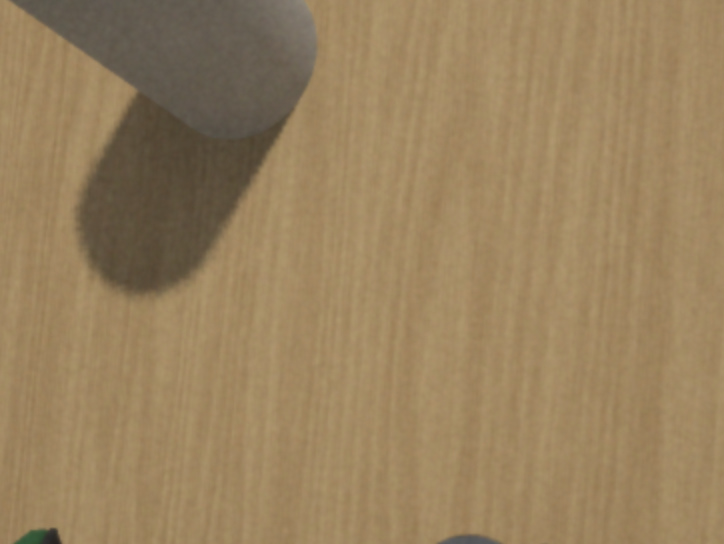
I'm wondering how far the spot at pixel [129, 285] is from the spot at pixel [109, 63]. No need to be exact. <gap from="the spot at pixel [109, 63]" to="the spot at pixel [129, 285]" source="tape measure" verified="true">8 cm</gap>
8 cm.

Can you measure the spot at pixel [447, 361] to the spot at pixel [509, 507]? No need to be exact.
4 cm.

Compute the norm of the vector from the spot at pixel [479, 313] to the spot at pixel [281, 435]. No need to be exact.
7 cm.

